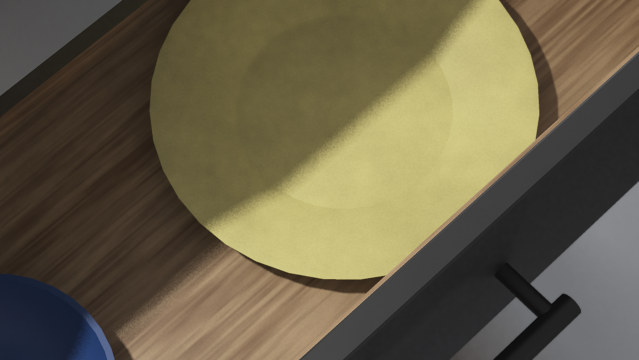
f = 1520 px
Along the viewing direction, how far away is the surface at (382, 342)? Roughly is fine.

56 centimeters

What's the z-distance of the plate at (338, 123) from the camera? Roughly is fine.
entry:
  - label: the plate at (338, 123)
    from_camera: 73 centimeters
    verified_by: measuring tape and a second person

73 centimeters

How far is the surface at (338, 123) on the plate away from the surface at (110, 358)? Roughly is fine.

16 centimeters

